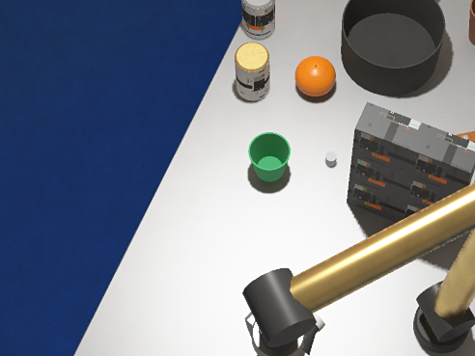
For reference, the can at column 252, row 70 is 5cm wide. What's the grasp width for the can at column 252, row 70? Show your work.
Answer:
True span ~ 5.0 cm (as stated)
No estimate is needed, so the answer is 5.0 cm.
